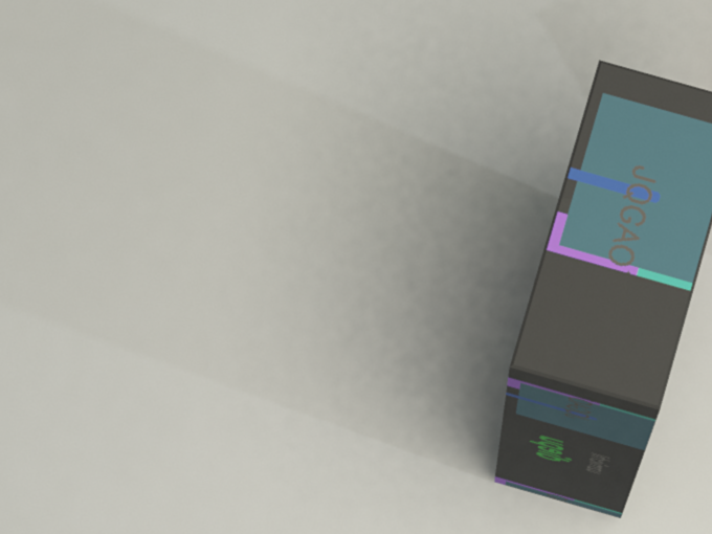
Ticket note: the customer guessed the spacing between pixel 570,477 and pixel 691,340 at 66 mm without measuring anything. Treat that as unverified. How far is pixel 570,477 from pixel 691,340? 76 mm.
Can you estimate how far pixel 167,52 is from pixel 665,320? 253 mm.
